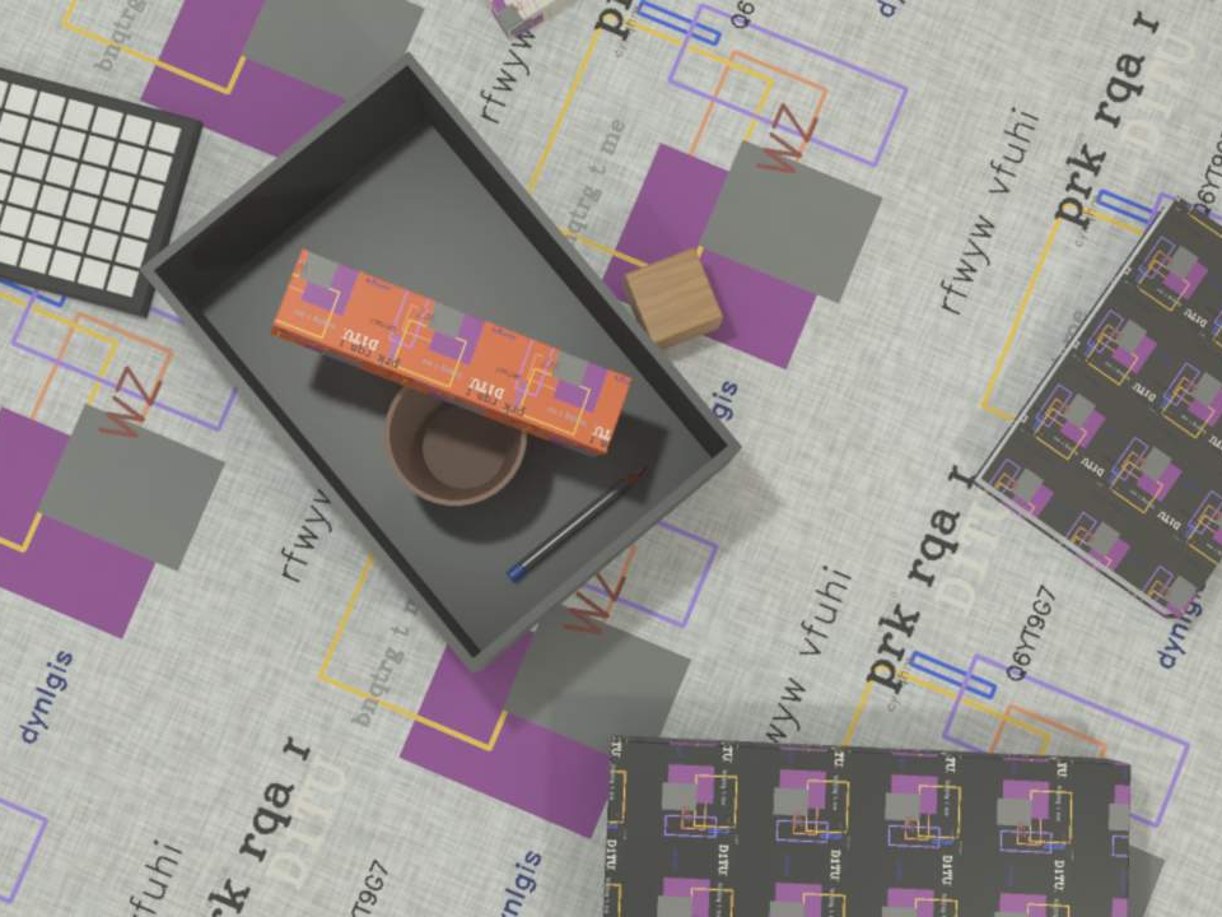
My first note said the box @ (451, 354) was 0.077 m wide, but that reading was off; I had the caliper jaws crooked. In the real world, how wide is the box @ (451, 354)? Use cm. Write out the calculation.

Distance ≈ 108.4 cm
Edge pixels: (436, 396), (468, 314)
Size in the image = sqrt((468 - 436)^2 + (396 - 314)^2) = 88 px
Focal length ≈ 1920 px
True size = distance * size in the image / focal length = 108.4 * 88 / 1920 = 5.0 cm
